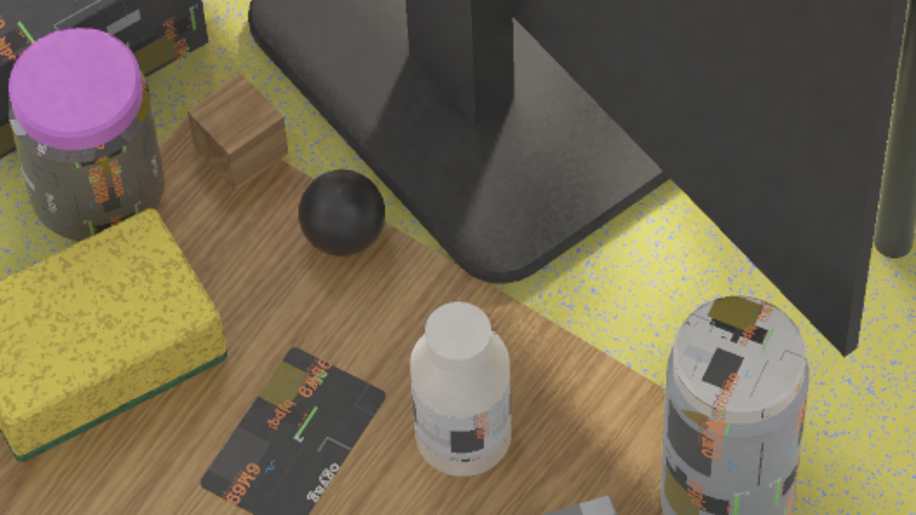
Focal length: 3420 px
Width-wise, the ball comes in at 0.04 metres.
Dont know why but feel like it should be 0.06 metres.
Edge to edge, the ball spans 0.04 metres.
